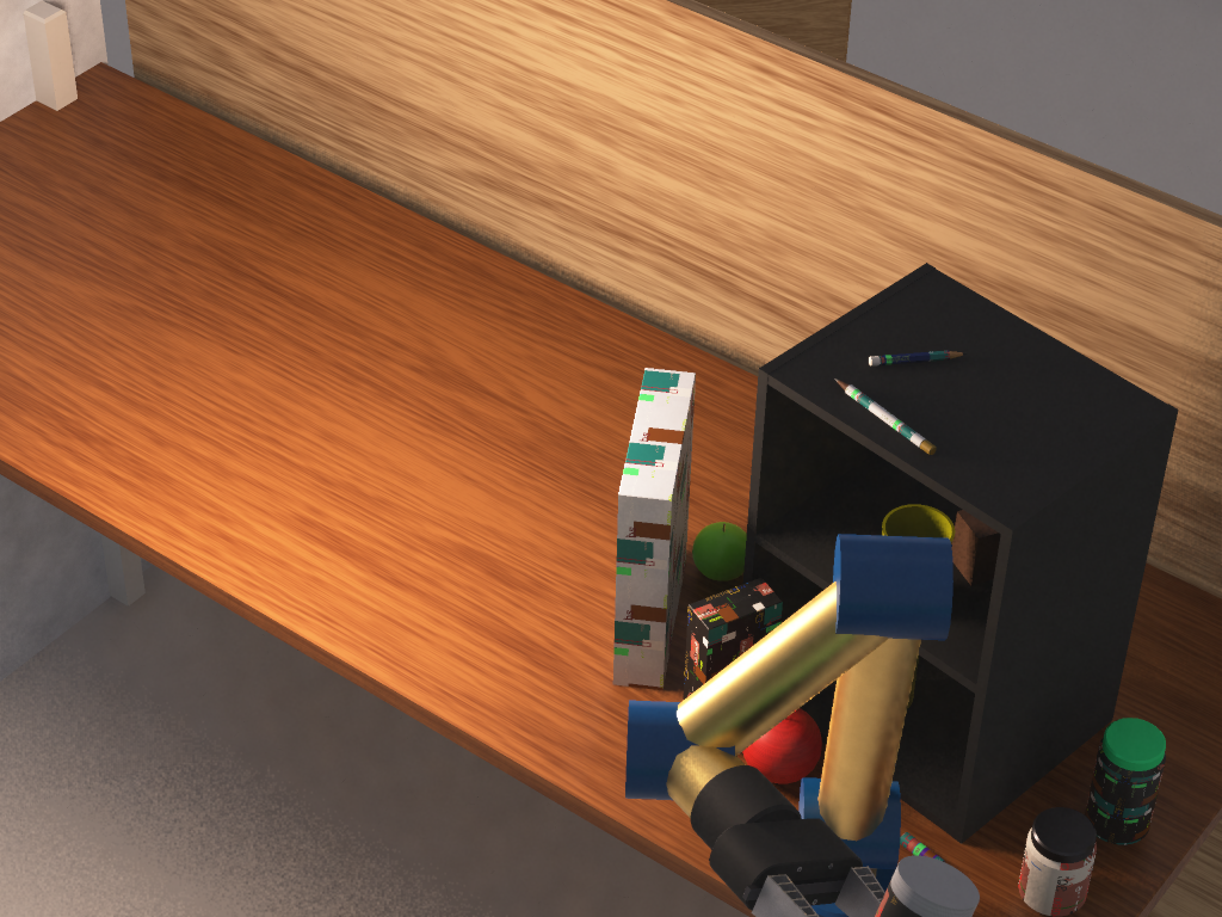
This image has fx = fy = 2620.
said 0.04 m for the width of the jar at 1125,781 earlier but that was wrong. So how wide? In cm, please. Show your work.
Distance from the camera ~ 257.7 cm
Endpoints: (1093, 774), (1157, 788)
Size in pixels = sqrt((1157 - 1093)**2 + (788 - 774)**2) = 66 px
Physical size = distance from the camera * size in pixels / focal length = 257.7 * 66 / 2620 = 6.5 cm
